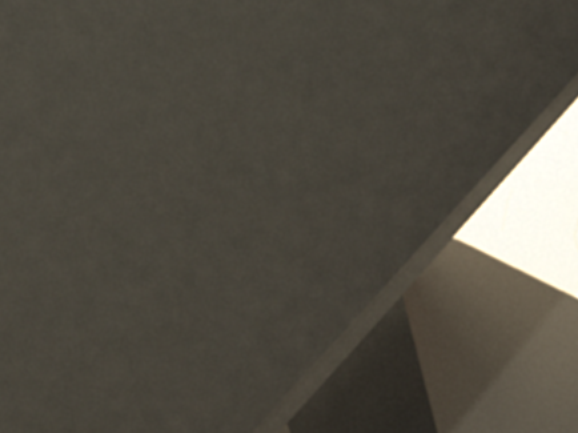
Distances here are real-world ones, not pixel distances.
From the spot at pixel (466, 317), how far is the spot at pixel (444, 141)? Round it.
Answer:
15 cm.
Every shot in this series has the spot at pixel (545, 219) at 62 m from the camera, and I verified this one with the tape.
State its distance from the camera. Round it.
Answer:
That 62 m doesn't fit this picture. I'd estimate 62 cm.
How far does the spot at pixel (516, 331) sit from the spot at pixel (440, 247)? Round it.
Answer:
12 cm.
